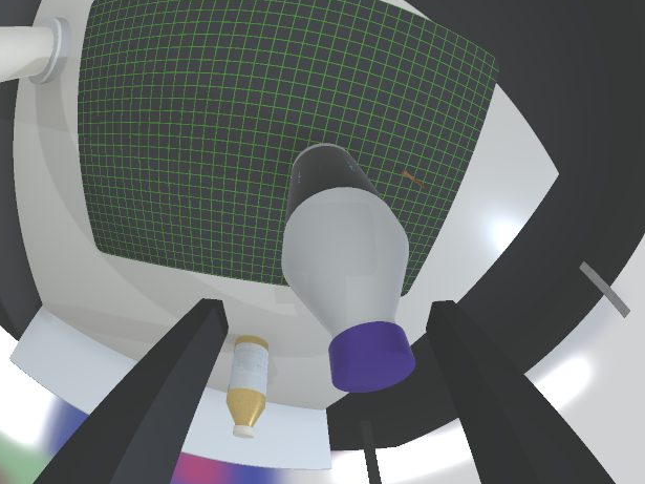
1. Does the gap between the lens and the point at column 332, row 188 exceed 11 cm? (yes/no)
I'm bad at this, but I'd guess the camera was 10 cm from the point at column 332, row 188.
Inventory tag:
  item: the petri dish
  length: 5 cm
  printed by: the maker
Yes
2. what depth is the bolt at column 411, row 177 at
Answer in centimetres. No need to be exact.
26
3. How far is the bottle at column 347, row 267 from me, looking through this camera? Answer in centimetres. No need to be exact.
10
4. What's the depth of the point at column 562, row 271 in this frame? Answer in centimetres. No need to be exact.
149
